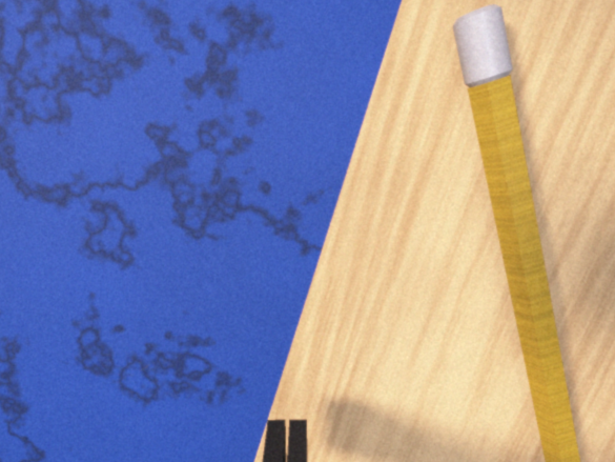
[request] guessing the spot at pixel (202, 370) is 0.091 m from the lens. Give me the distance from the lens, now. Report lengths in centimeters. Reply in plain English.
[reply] The depth is 11.1cm.
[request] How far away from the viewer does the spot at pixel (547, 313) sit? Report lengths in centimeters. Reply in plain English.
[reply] 9.9cm or so.
